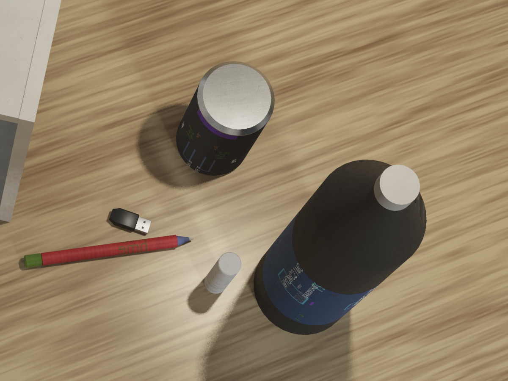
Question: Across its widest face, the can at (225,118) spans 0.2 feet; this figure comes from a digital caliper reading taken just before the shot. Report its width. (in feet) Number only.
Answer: 0.2

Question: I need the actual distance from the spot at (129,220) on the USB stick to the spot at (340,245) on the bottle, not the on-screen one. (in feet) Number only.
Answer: 0.9

